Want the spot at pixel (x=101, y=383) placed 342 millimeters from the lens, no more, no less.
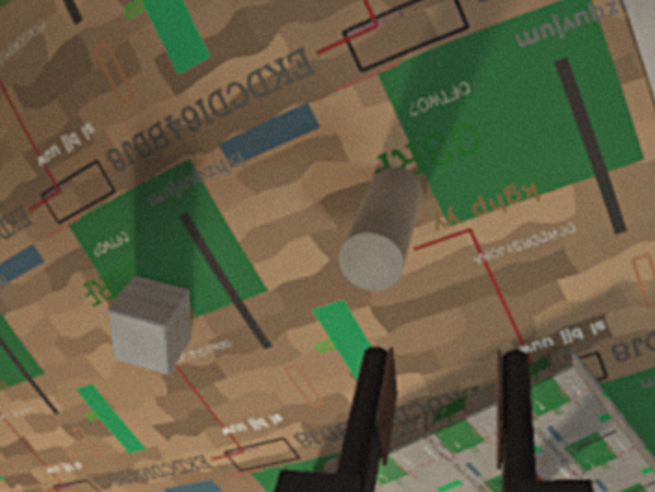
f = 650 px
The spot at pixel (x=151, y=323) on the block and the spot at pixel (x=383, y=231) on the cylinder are 167 millimeters apart.
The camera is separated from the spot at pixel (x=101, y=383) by 463 millimeters.
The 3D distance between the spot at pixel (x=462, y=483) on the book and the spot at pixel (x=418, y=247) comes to 168 millimeters.
